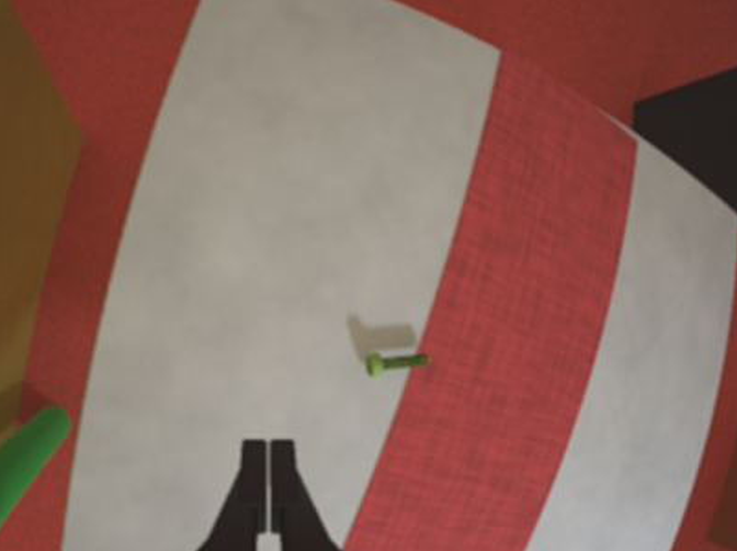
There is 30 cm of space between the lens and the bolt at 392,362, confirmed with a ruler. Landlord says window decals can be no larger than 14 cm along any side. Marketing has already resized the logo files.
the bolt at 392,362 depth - 30 cm
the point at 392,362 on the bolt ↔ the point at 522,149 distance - 18 cm
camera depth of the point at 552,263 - 36 cm
